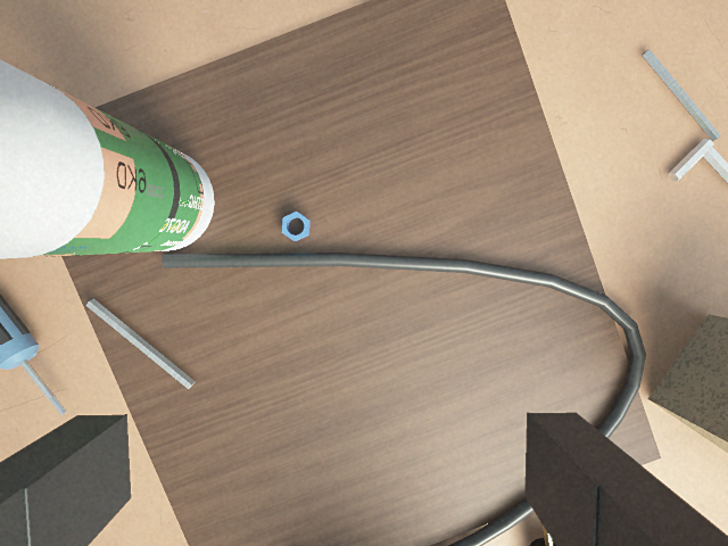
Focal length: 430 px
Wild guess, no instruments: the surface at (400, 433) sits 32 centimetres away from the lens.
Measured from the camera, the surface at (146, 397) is 22.5 centimetres away.
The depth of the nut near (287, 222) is 21.3 centimetres.
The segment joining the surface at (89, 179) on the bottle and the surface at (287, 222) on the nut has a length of 10.3 centimetres.
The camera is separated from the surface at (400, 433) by 22.9 centimetres.
